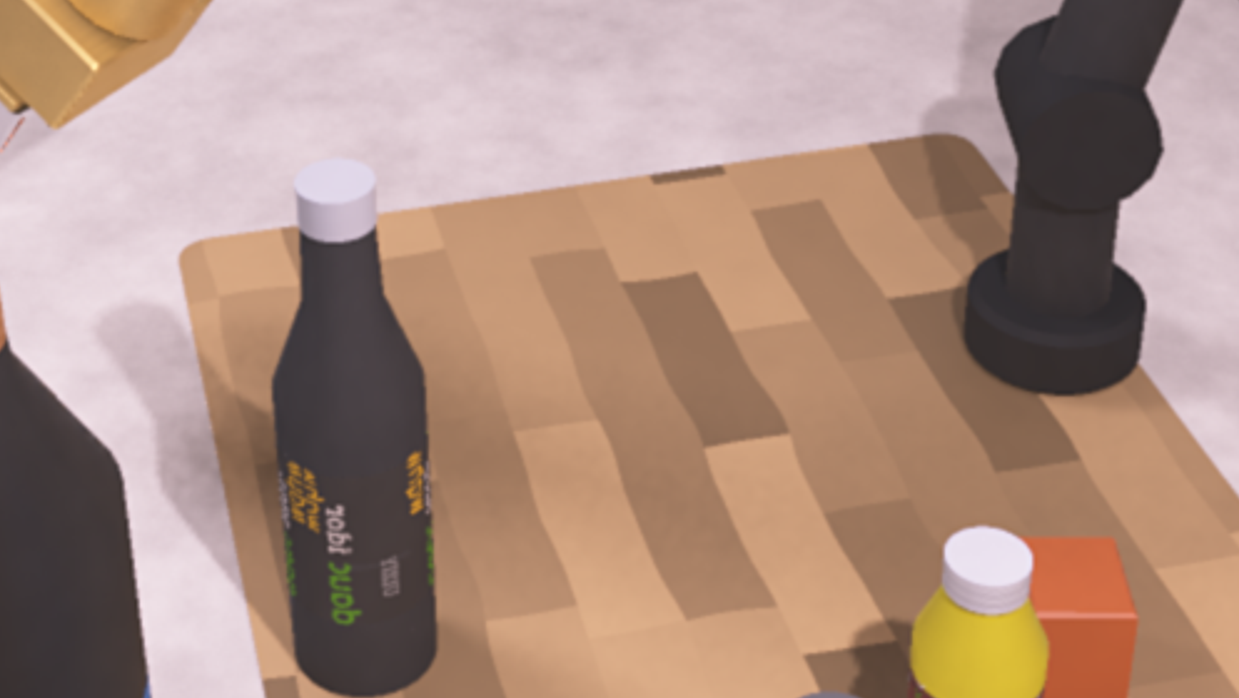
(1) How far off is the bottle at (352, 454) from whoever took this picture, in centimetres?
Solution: 93.1
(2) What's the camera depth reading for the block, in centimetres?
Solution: 94.6
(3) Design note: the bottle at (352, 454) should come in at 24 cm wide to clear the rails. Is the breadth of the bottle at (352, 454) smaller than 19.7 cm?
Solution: Yes.
